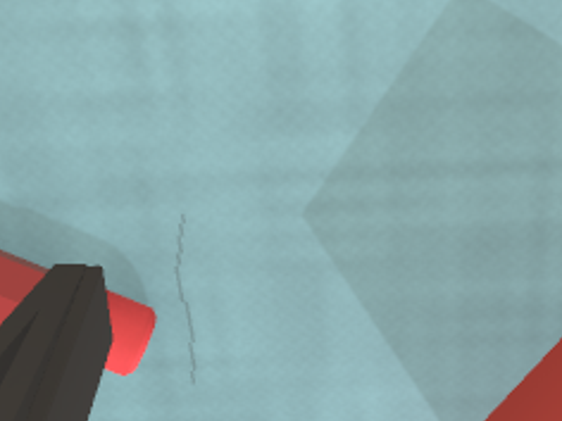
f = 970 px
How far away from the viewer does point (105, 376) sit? Point (105, 376) sits about 16 centimeters away.
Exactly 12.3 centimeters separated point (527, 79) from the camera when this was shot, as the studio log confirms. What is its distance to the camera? It's 12.3 centimeters away.
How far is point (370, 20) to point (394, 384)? 6 centimeters
